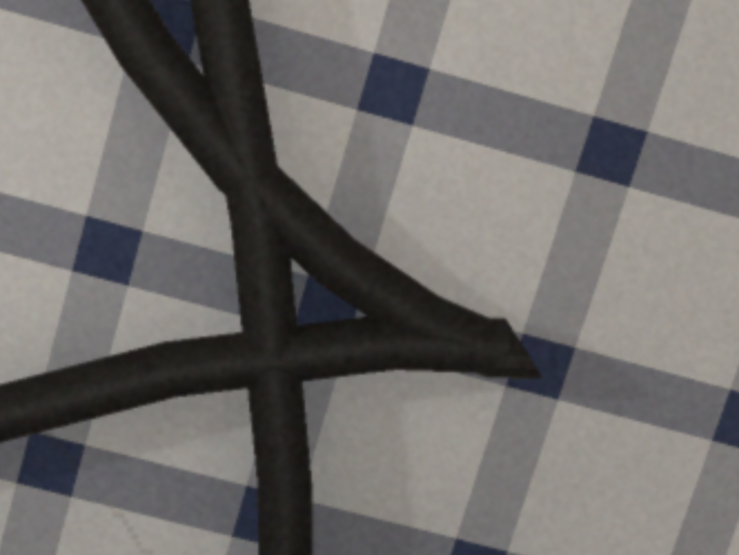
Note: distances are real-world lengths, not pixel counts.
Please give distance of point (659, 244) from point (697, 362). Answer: about 1.3 cm
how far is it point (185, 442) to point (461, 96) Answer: about 4.5 cm
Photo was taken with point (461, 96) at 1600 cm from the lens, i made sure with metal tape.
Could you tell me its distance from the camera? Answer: Roughly 15 cm. The 1600 cm figure must have the wrong number or unit.
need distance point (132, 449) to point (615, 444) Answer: about 5 cm
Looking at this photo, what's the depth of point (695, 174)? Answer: about 15.5 cm
